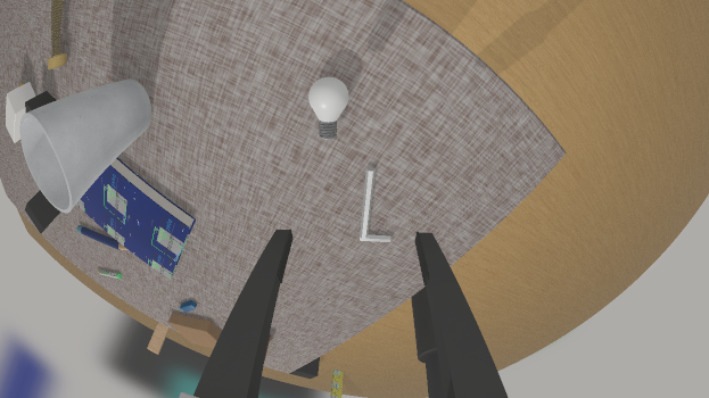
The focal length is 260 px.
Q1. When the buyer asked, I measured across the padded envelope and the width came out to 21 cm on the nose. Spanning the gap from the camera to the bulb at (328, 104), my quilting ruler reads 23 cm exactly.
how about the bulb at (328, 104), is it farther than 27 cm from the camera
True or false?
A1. false

